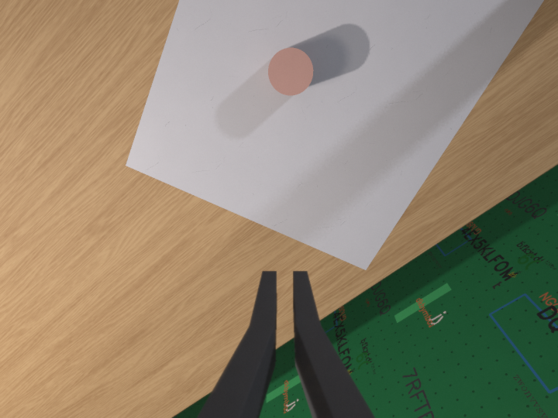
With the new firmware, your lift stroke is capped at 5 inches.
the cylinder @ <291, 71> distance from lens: 14 inches
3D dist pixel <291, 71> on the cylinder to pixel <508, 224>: 24 inches
